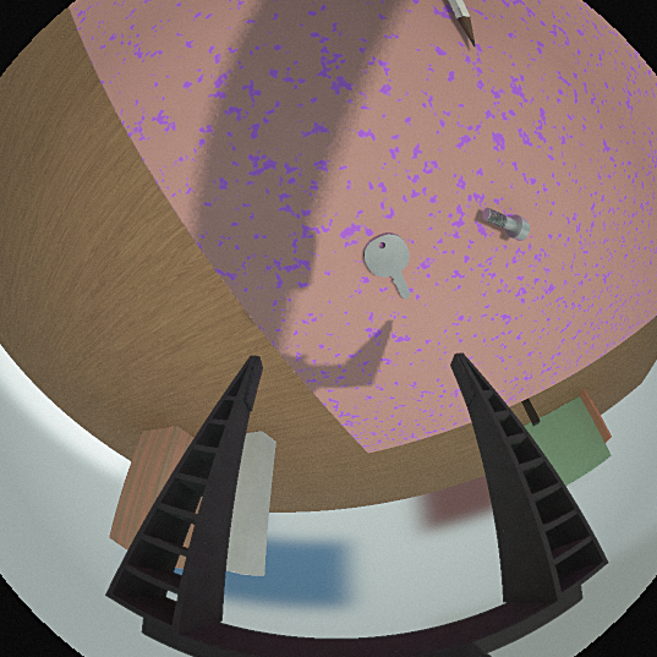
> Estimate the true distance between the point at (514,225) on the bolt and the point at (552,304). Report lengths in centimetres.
10.4 cm
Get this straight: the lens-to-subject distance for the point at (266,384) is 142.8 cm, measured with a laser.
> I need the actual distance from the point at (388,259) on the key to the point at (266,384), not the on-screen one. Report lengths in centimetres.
139.6 cm
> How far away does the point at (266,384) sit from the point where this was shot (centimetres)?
142.8 cm
